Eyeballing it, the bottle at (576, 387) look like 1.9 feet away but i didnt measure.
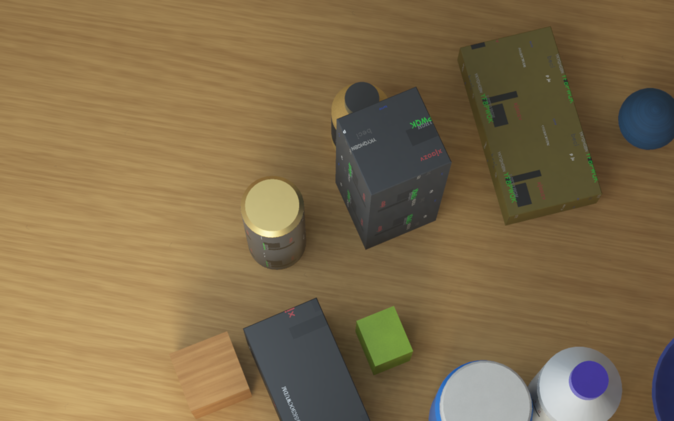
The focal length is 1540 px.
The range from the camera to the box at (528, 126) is 4.6 feet.
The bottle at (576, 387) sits 4 feet from the camera.
